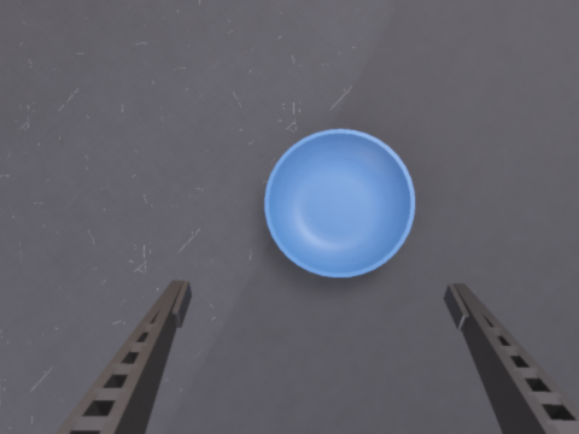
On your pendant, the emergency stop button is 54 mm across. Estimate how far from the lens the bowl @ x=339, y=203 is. Roughly 286 mm.
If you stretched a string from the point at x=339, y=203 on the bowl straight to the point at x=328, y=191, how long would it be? Roughly 13 mm.
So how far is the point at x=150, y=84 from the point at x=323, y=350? Roughly 268 mm.
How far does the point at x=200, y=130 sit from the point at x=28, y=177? Roughly 163 mm.
